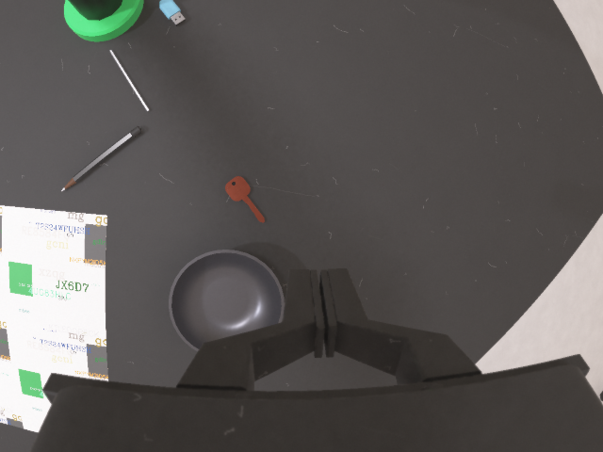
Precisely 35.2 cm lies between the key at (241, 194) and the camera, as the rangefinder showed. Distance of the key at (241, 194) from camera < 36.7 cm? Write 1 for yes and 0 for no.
1

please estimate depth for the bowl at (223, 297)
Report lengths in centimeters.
~35.8 cm.

